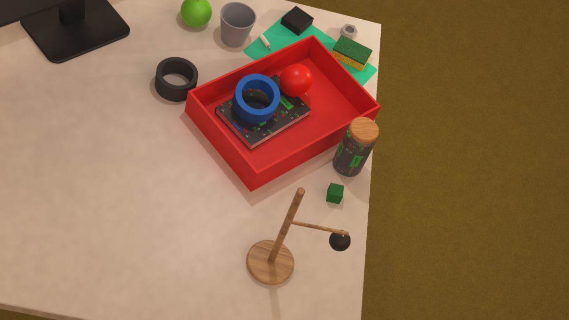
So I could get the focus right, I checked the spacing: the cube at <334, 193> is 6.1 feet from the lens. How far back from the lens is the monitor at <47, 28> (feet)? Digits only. 6.5
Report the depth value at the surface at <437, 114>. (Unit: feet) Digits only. 10.4
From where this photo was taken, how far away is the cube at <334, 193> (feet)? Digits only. 6.1
